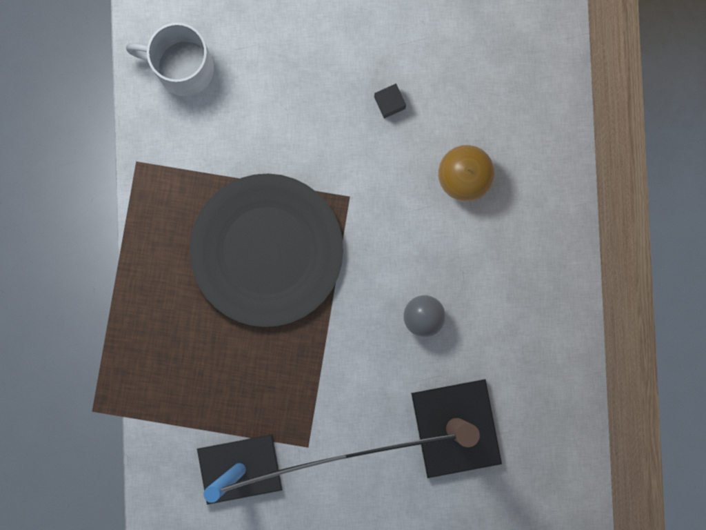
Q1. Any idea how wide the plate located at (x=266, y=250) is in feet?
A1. ~0.7 ft

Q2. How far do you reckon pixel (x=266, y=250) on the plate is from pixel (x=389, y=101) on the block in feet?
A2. ~0.9 ft

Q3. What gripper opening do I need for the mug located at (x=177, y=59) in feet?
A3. ~0.3 ft

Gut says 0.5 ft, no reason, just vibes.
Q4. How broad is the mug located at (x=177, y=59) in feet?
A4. ~0.3 ft

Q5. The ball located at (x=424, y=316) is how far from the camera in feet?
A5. ~6.7 ft

